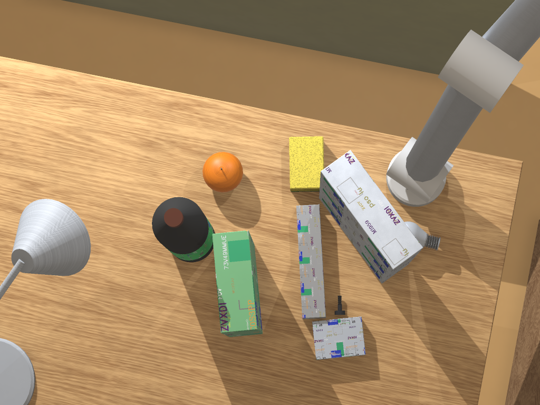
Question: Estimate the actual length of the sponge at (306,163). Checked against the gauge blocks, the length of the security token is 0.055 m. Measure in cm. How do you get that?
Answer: Distance ≈ 226.6 cm
Edge pixels: (306, 136), (307, 190)
Apparent size = √((307 − 306)² + (190 − 136)²) = 54 px
Focal length ≈ 1250 px
True size = distance × apparent size ÷ focal length = 226.6 × 54 ÷ 1250 = 9.8 cm
